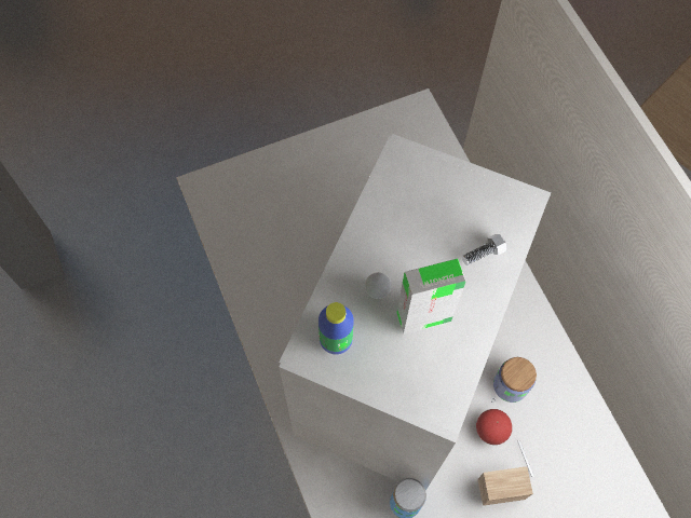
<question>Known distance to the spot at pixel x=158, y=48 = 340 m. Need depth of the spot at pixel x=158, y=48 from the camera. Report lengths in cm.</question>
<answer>Roughly 341 cm. The 340 m figure must have the wrong number or unit.</answer>
